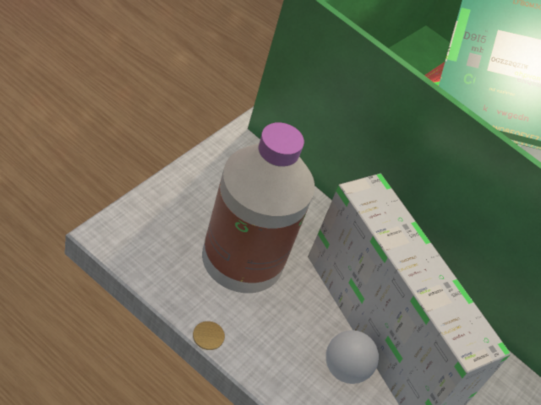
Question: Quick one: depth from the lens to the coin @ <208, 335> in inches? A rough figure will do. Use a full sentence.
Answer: Relative to the camera, the coin @ <208, 335> sits at a depth of 25 inches.

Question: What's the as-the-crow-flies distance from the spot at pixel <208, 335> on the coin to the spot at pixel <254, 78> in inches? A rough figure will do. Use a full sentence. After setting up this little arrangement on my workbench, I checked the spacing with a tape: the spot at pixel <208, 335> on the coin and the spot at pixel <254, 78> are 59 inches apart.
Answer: A string stretched from the spot at pixel <208, 335> on the coin to the spot at pixel <254, 78> would measure 59 inches.

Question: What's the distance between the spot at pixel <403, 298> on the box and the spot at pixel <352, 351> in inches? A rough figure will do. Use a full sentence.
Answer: A straight line from the spot at pixel <403, 298> on the box to the spot at pixel <352, 351> would be 2 inches long.

